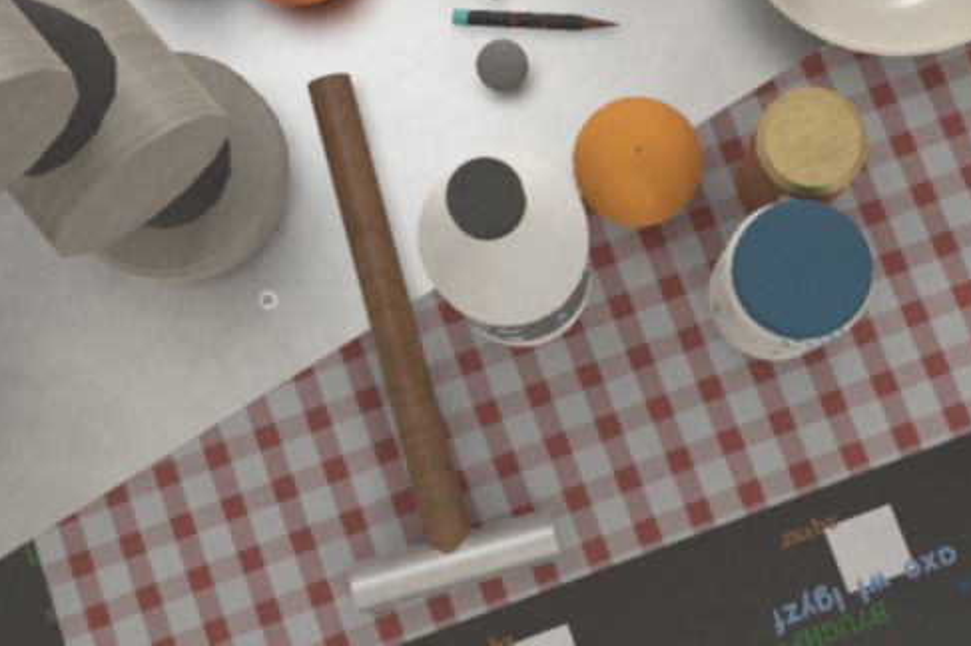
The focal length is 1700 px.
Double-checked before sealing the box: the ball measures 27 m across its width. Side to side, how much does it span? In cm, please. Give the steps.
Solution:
27 m can't be right, so I'll go by the picture.
Distance from the camera ≈ 93.1 cm
Edge pixels: (477, 65), (527, 65)
Size in the image = 527 − 477 = 50 px
Physical size = distance from the camera × size in the image ÷ focal length = 93.1 × 50 ÷ 1700 = 2.7 cm
